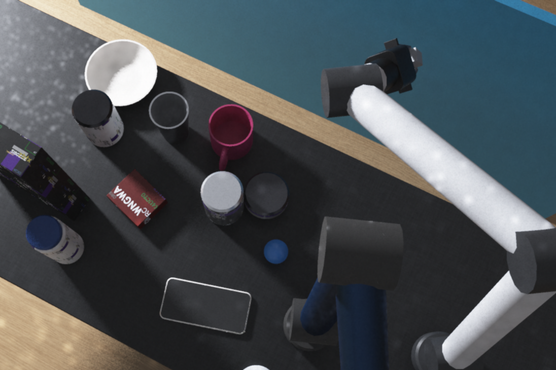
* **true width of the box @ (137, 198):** 9 cm
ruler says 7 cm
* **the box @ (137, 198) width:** 7 cm
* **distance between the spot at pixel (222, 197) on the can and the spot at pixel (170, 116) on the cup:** 18 cm
